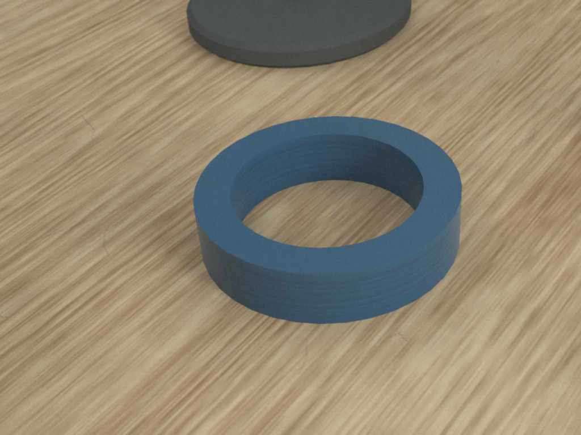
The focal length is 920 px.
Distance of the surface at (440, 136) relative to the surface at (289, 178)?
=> 0.078 metres.
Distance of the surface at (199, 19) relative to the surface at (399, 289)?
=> 0.245 metres.
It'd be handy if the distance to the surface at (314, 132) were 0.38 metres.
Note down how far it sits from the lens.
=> 0.392 metres.
